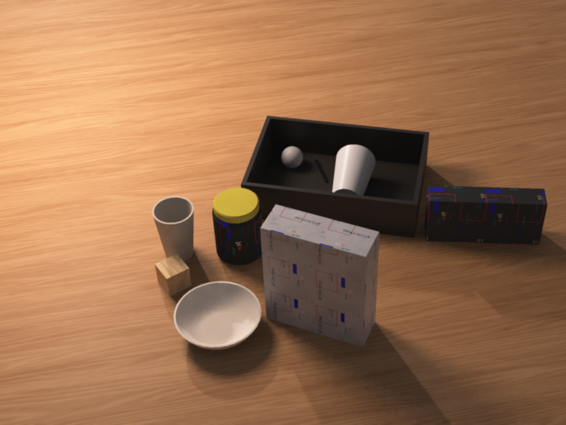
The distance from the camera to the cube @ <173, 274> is 1.5 metres.
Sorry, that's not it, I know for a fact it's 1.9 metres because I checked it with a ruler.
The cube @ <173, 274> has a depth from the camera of 1.9 metres.
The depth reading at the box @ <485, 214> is 2 metres.
